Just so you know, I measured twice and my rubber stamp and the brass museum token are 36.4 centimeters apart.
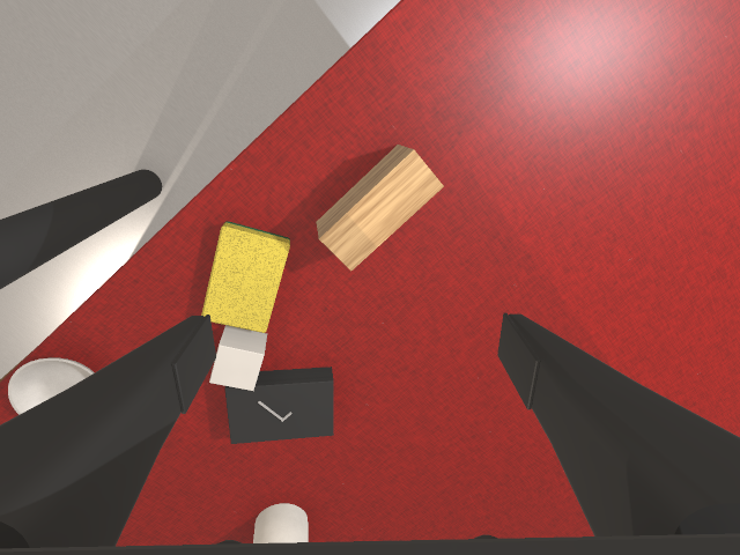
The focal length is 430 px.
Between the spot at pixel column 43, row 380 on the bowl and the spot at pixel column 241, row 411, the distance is 22.8 centimeters.
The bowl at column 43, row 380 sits 49.6 centimeters from the camera.
